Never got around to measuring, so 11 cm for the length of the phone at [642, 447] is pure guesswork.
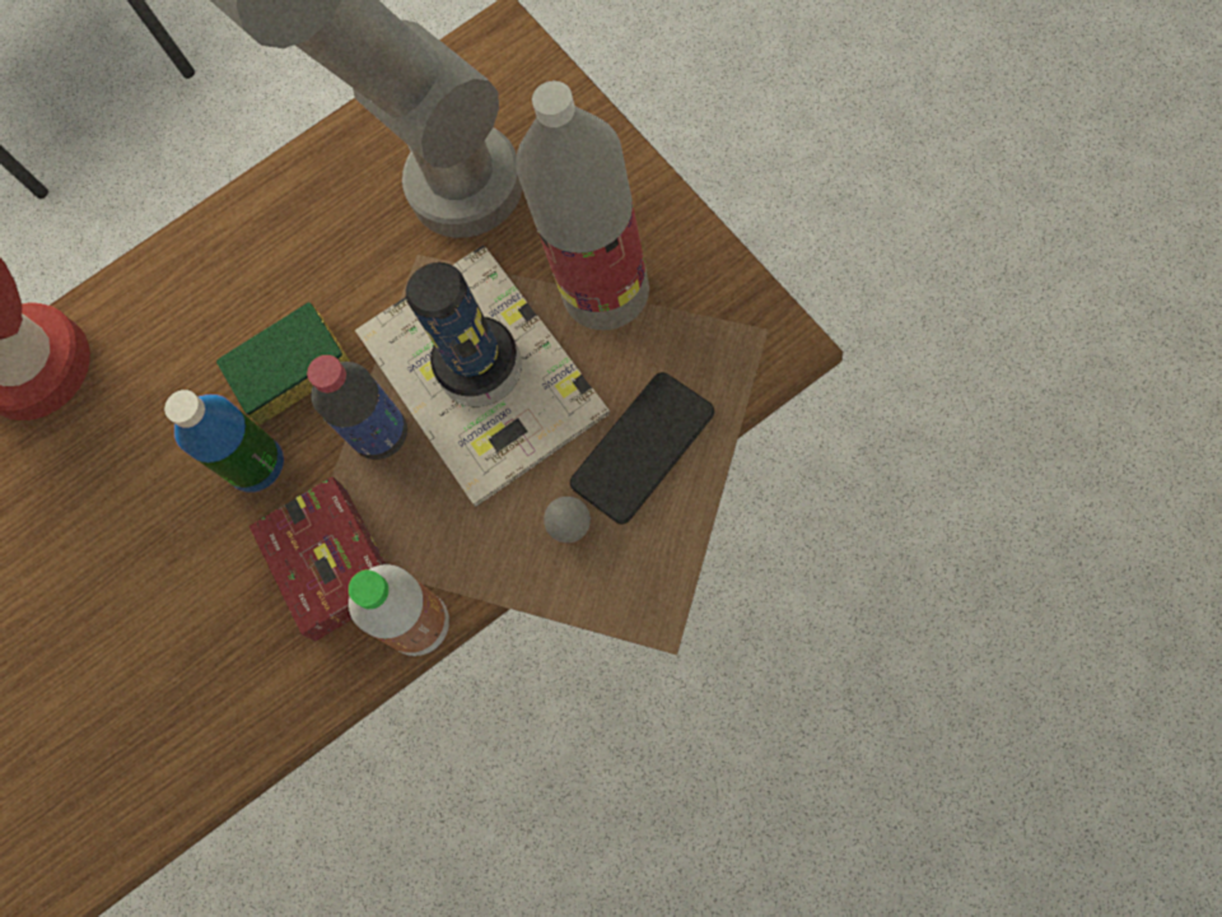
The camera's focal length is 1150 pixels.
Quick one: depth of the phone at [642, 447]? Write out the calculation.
True size ≈ 14.5 cm
Opposite edges: (594, 506), (688, 389)
Apparent size = sqrt((688 - 594)^2 + (506 - 389)^2) = 150 px
Distance from the camera = focal length * true size / apparent size = 1150 * 14.5 / 150 = 111.2 cm
